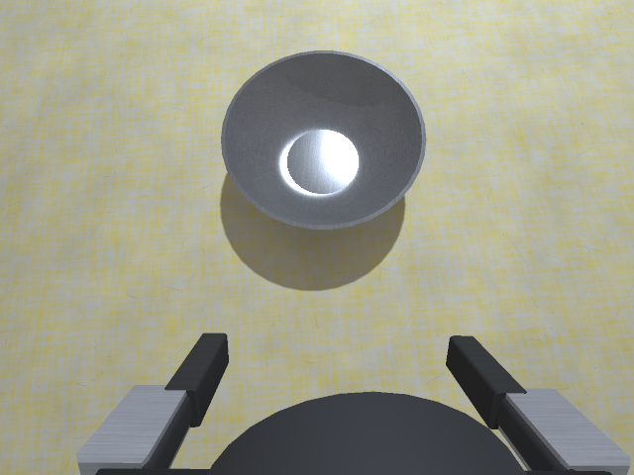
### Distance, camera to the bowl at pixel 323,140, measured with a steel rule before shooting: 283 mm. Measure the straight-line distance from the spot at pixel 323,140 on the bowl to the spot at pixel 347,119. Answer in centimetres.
3.3

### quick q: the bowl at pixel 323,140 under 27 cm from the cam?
no

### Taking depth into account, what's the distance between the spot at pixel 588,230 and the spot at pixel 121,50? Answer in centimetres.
55.1

